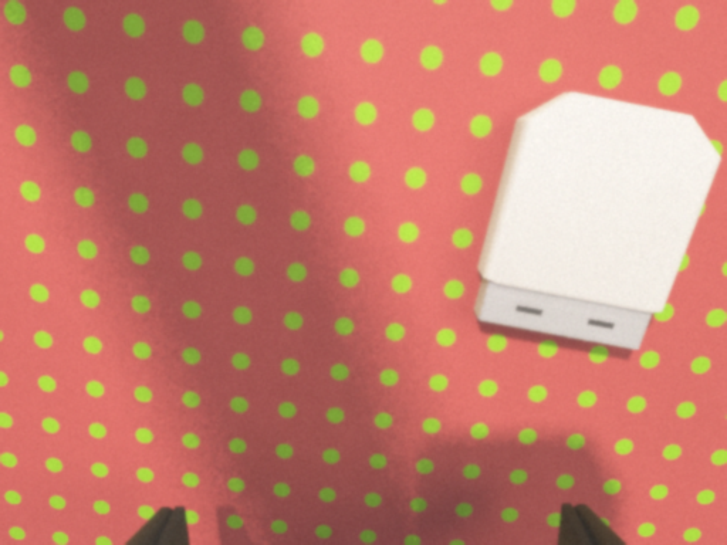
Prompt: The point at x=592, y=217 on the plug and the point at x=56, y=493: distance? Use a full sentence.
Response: Going straight from the point at x=592, y=217 on the plug to the point at x=56, y=493 covers 5 inches.

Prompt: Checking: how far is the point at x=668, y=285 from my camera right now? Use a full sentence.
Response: The point at x=668, y=285 sits 4 inches from the camera.

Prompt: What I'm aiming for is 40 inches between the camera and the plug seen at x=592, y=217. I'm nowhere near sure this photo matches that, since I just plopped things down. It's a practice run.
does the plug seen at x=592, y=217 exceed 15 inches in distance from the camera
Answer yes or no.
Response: No.

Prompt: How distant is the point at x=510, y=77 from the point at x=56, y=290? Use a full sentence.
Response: Taking depth into account, the point at x=56, y=290 and the point at x=510, y=77 are 4 inches apart.

